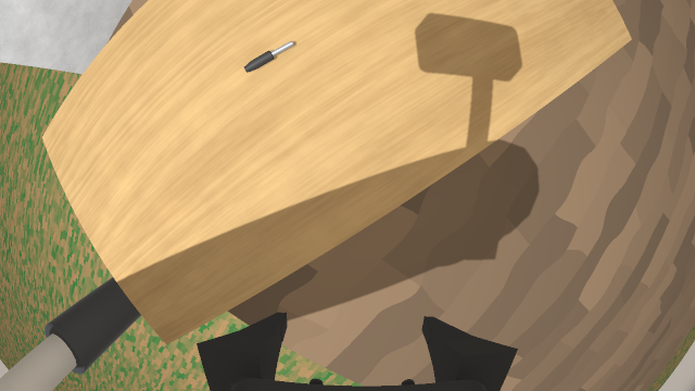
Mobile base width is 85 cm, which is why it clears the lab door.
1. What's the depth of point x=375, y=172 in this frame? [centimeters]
21.9 centimeters
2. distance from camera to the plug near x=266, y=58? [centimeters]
19.5 centimeters
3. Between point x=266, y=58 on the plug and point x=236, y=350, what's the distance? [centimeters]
18.7 centimeters
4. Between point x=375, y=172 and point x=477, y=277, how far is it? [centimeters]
13.2 centimeters
